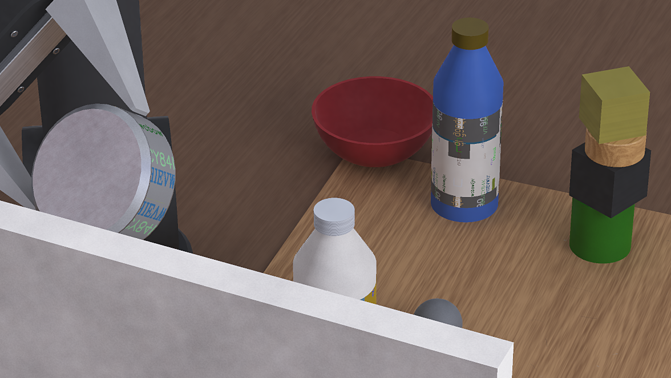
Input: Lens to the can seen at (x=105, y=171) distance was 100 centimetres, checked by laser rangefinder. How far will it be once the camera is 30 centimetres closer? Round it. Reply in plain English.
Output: That would be 70 centimetres.
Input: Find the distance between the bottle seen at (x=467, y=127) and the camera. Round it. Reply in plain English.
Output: 141 centimetres from the camera.
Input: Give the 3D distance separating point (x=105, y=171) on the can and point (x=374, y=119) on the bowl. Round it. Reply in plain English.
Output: It comes to 57 centimetres.
